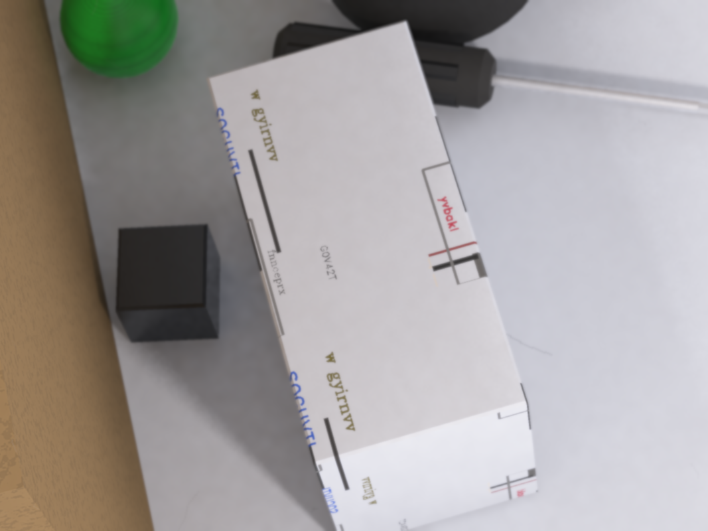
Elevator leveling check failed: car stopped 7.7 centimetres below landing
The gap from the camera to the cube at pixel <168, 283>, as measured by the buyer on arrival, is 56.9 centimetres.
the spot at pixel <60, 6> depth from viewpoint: 62.6 centimetres
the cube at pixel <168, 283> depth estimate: 56.9 centimetres
